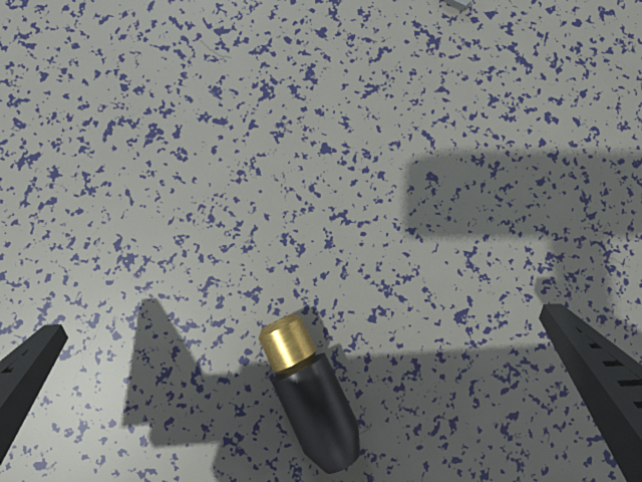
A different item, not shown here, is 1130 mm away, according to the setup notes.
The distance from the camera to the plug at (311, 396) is 112 mm.
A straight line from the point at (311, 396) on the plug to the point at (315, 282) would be 34 mm long.
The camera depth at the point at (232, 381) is 127 mm.
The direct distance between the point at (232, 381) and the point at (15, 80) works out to 114 mm.
